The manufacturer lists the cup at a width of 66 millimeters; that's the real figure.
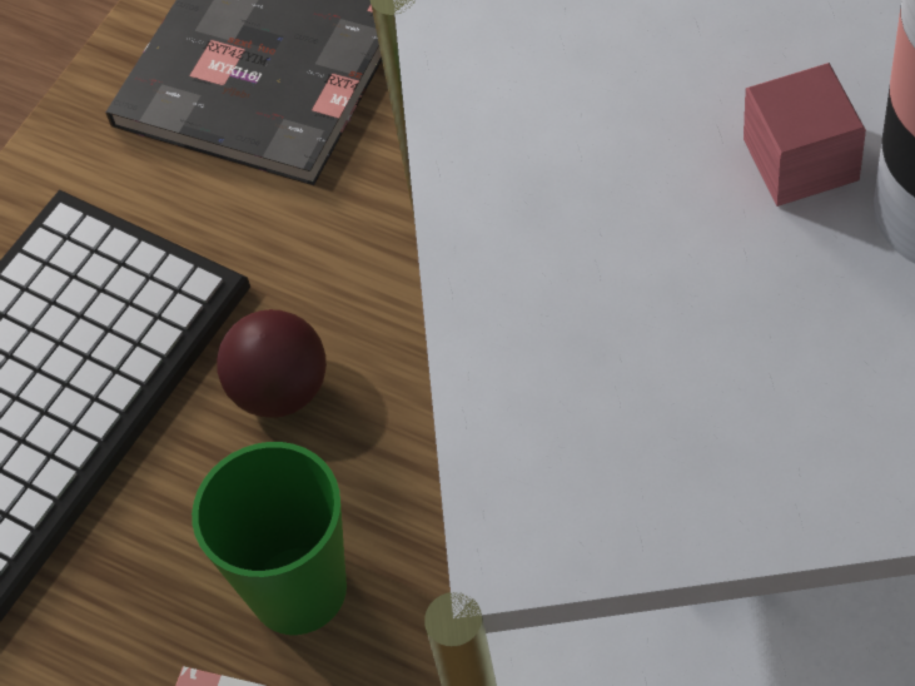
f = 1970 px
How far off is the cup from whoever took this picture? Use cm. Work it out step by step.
True size = 6.6 cm (your figure)
Opposite edges: (200, 544), (342, 534)
Apparent size = sqrt((342 - 200)^2 + (544 - 534)^2) = 142 px
Distance from the camera = focal length * true size / apparent size = 1970 * 6.6 / 142 = 91.6 cm
